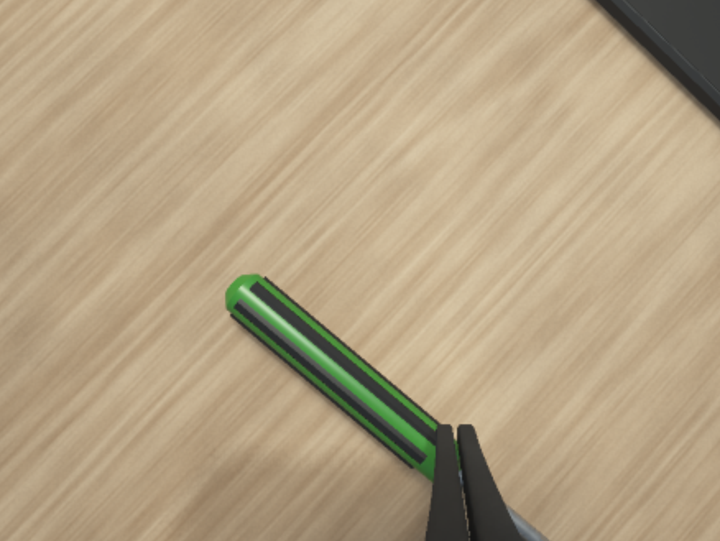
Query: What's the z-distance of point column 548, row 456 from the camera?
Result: Close to 16 centimeters.
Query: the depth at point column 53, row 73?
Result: Approximately 17.1 centimeters.
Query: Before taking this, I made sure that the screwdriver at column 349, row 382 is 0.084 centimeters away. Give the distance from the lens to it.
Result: That 0.084 centimeters doesn't fit this picture. I'd estimate 15.1 centimeters.
